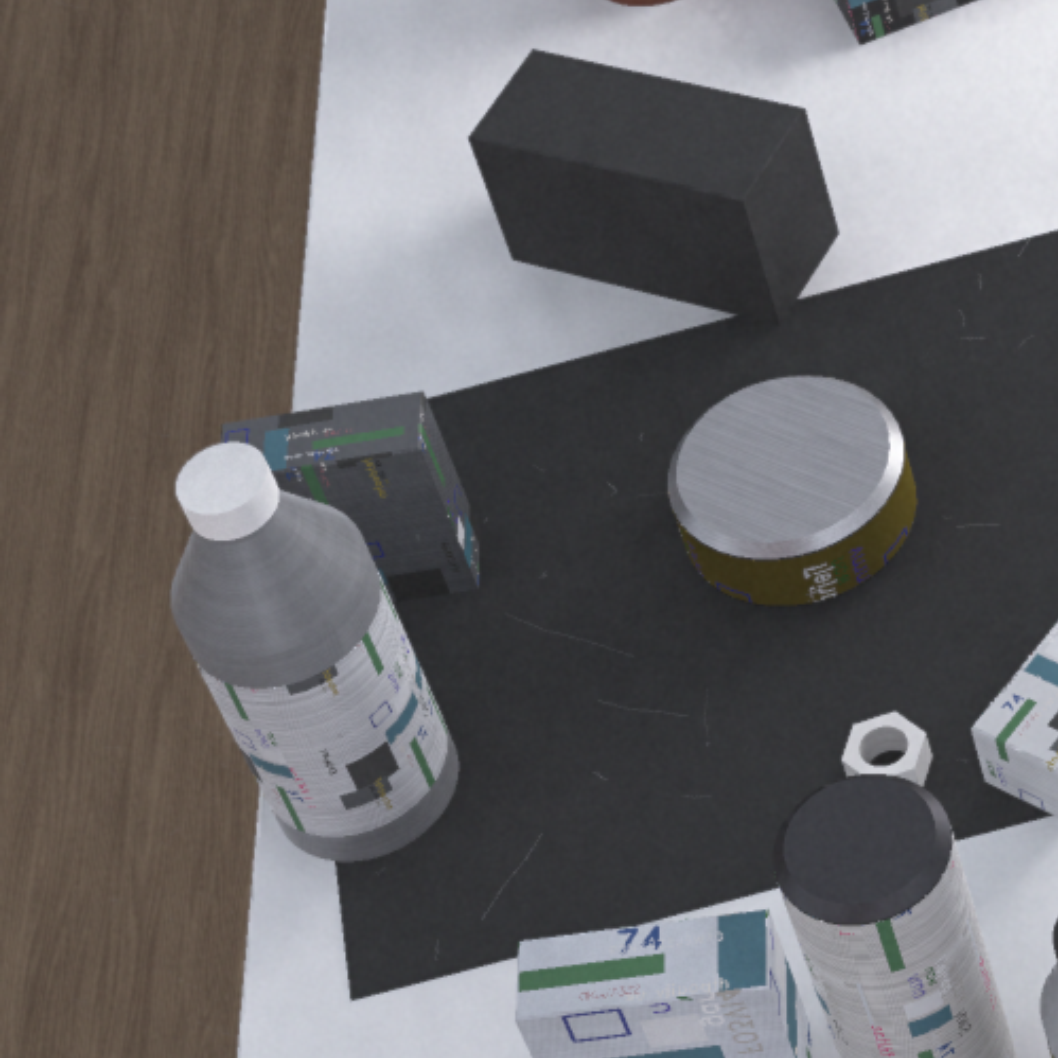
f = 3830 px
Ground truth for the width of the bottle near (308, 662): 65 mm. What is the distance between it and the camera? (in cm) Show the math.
True size = 6.5 cm (given)
Edge pixels: (212, 694), (392, 604)
Size in pixels = √((392 − 212)² + (694 − 604)²) = 201 px
Depth = focal length × true size / size in pixels = 3830 × 6.5 / 201 = 123.9 cm
